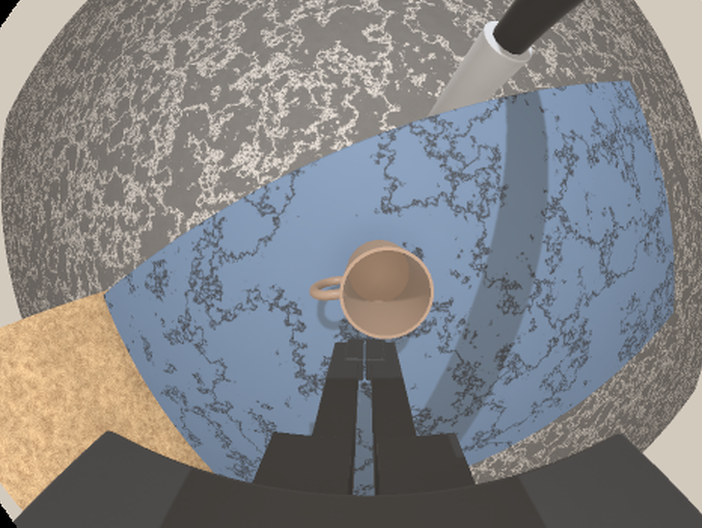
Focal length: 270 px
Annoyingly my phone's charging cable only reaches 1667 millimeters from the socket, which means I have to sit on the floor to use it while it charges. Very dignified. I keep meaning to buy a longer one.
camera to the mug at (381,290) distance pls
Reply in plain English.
I'd estimate 344 millimeters.

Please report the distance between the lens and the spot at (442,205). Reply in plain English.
About 330 millimeters from the camera.

